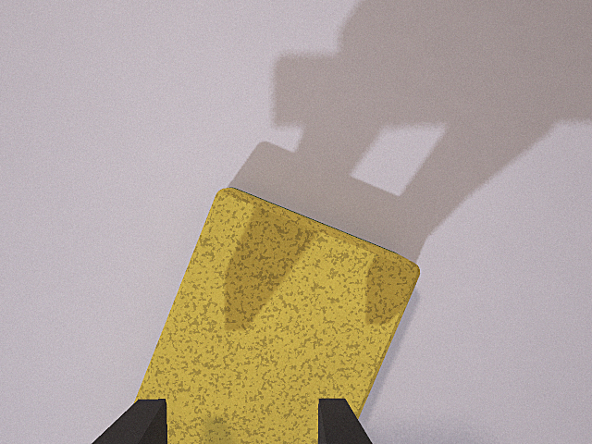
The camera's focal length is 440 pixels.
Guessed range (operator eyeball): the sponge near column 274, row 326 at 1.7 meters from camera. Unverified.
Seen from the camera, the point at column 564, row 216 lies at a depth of 0.17 meters.
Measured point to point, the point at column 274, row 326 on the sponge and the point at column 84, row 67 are 0.11 meters apart.
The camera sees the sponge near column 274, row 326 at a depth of 0.14 meters.
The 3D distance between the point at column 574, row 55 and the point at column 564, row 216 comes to 0.06 meters.
